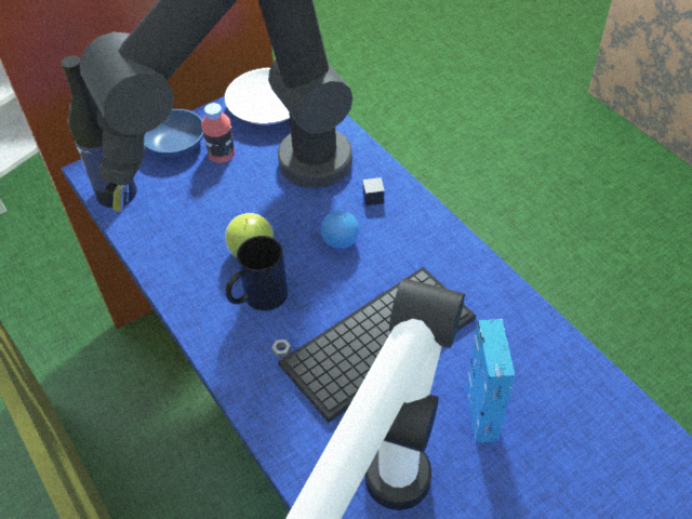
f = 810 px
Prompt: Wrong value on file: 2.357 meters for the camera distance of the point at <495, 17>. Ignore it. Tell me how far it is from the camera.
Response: Estimated at 3.008 meters.

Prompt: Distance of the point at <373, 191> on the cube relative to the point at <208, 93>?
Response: That's roughly 0.567 meters.

